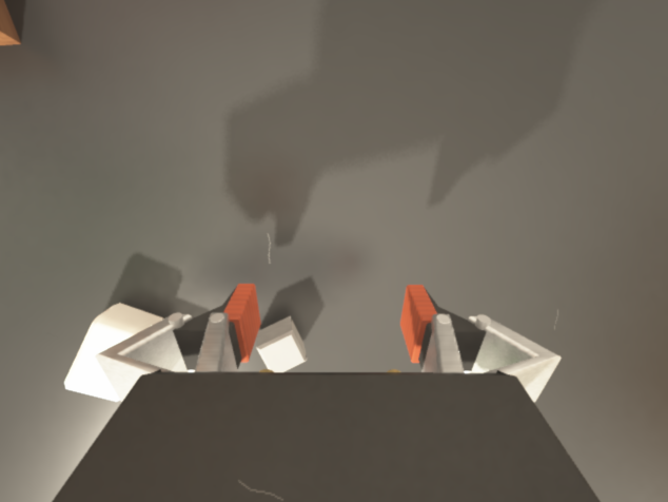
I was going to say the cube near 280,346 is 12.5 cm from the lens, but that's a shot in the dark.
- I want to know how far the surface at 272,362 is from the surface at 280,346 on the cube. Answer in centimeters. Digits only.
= 1
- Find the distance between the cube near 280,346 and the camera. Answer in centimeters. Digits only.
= 14.4
